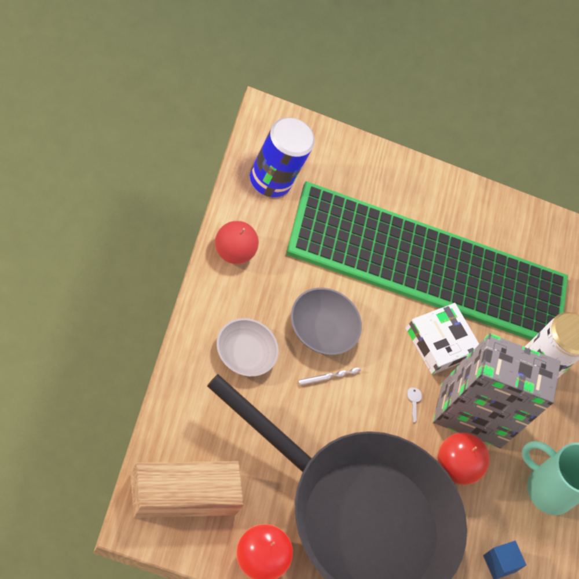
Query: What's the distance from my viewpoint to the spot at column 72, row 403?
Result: 2.48 m
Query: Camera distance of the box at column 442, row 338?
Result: 1.95 m
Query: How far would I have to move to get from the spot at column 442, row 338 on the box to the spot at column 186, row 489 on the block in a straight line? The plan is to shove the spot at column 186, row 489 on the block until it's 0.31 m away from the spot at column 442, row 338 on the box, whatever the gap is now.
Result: 0.46 m
